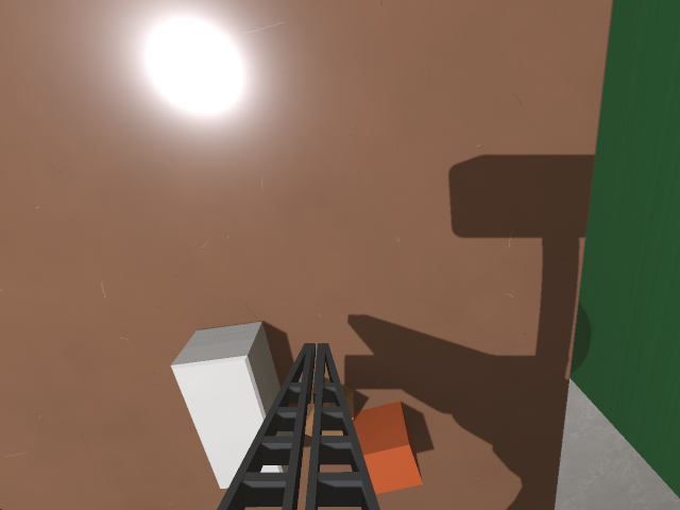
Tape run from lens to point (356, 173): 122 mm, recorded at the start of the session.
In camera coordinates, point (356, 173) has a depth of 122 mm.
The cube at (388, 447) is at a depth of 137 mm.
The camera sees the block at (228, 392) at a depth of 125 mm.
